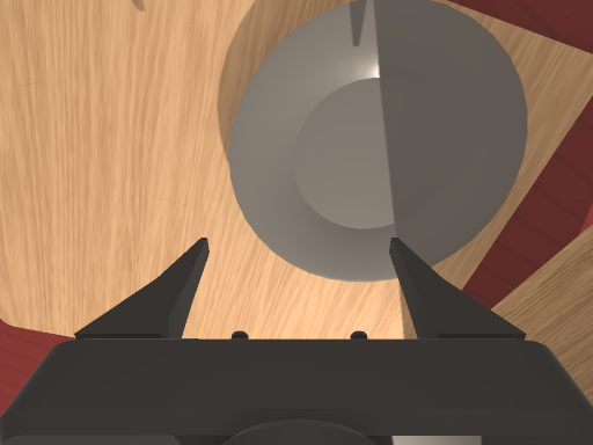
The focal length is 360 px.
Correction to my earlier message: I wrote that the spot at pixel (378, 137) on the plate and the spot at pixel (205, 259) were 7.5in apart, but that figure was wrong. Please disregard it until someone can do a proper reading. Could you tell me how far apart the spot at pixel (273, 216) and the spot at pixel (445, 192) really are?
~4.1in.
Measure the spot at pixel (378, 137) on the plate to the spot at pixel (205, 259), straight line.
~4.6in.
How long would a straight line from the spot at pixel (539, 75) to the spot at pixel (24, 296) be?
~14.2in.
